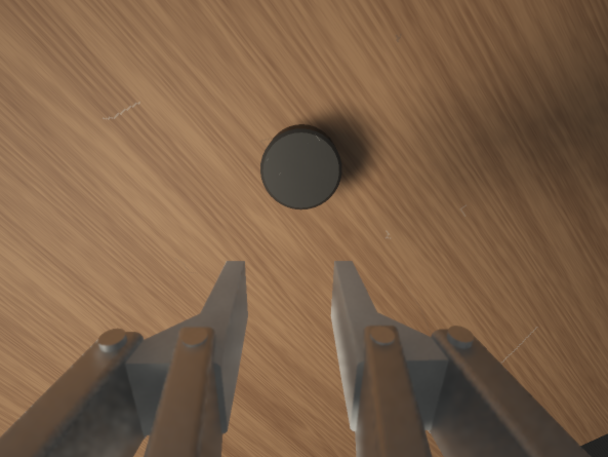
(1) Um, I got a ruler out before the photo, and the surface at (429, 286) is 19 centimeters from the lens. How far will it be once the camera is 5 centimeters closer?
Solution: 14 centimeters
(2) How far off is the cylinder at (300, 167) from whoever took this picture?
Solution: 14.4 centimeters
